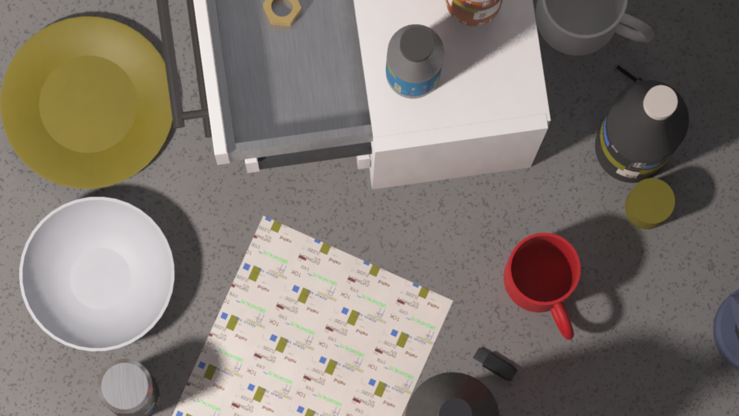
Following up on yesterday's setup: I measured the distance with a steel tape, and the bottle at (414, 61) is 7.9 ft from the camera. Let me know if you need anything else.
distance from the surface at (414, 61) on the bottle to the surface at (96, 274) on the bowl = 1.5 ft
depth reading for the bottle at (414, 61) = 7.9 ft
